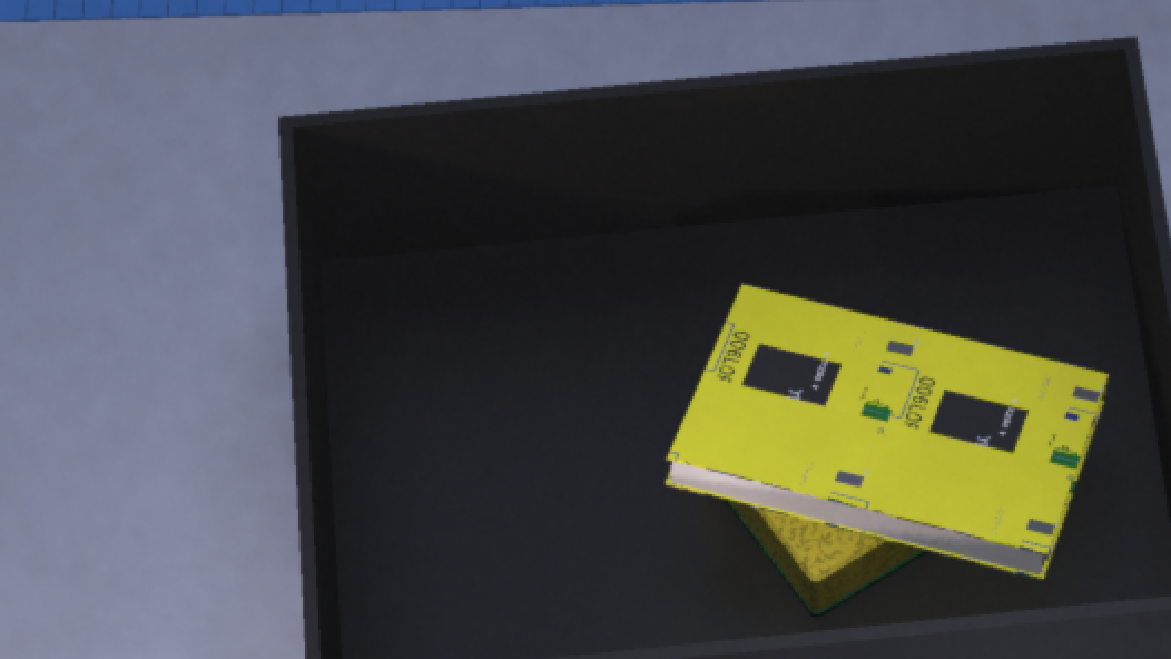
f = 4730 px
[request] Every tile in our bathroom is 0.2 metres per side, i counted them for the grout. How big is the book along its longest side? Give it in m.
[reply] Roughly 0.2 metres
